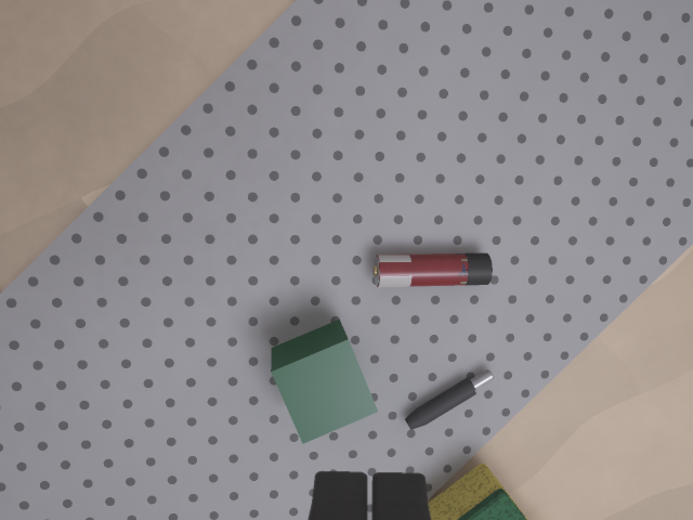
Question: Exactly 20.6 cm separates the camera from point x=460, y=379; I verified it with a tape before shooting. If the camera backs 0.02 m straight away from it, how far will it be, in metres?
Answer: 0.226 m

